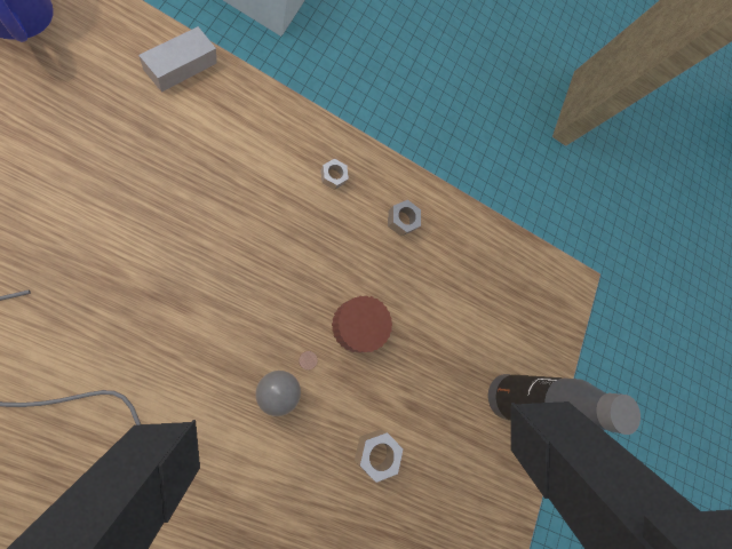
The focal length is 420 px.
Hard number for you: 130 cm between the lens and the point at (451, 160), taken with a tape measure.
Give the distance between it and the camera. Depth: 130 cm.
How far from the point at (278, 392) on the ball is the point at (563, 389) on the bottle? It comes to 20.9 cm.
